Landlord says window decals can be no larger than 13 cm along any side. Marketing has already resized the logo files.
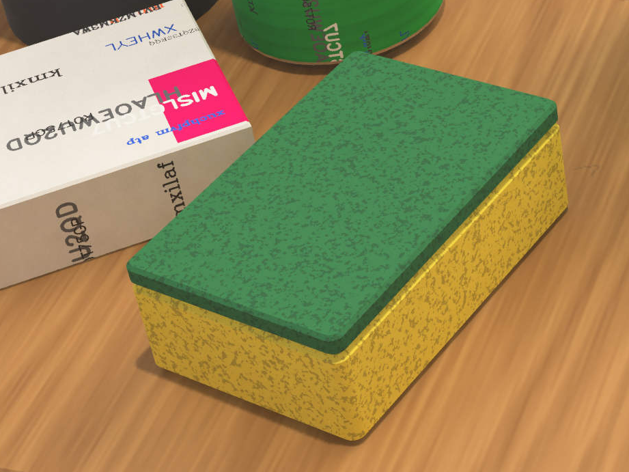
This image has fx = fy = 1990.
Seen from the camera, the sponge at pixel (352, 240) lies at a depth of 48 cm.
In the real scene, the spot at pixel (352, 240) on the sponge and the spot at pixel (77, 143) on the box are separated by 10.4 cm, point to point.
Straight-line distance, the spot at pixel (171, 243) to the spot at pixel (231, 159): 5.9 cm.
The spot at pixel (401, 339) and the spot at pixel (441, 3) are 16.7 cm apart.
